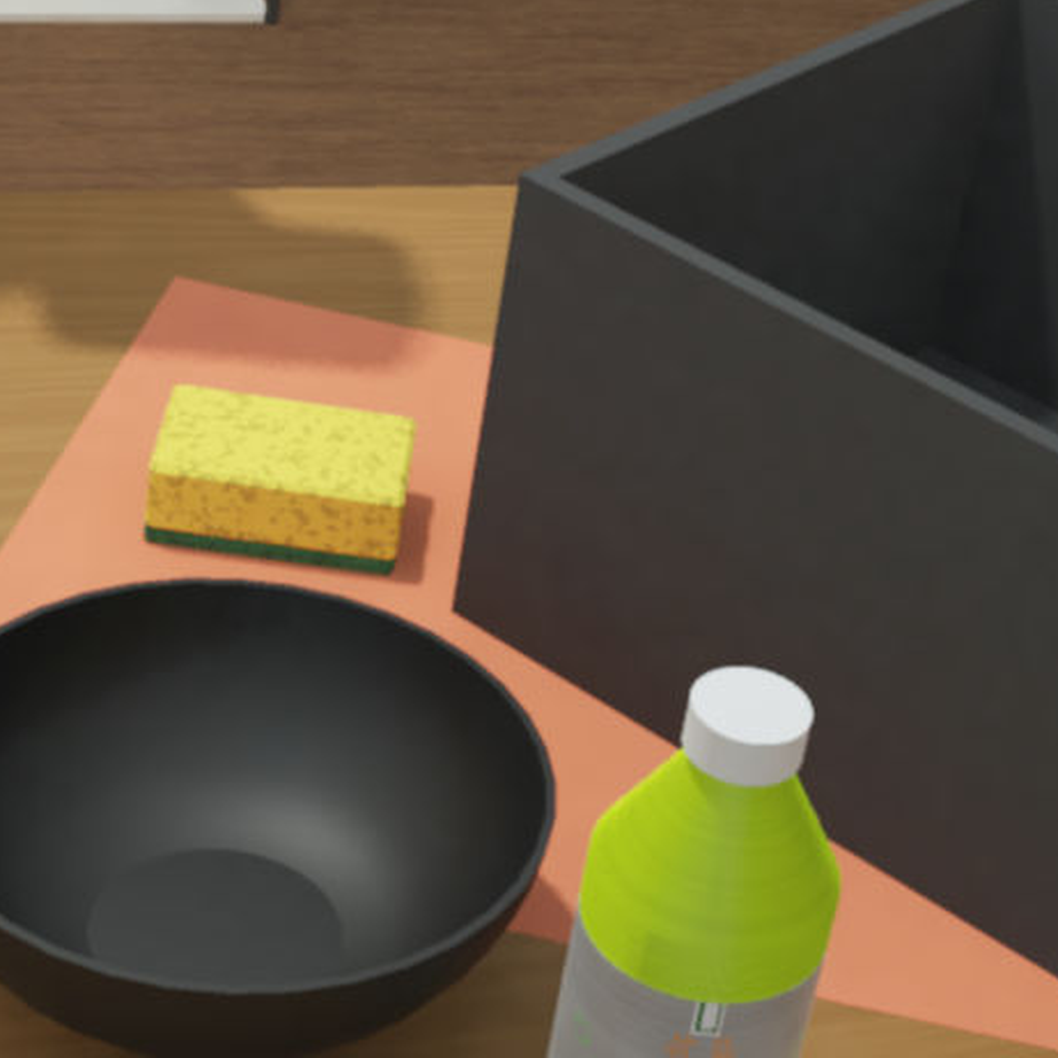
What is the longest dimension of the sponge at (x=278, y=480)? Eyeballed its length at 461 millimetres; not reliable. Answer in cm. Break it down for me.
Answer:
Depth ~ 100.6 cm
Edge pixels: (152, 462), (405, 498)
Size in the image = sqrt((405 - 152)**2 + (498 - 462)**2) = 256 px
Focal length ~ 2970 px
True size = depth * size in the image / focal length = 100.6 * 256 / 2970 = 8.7 cm
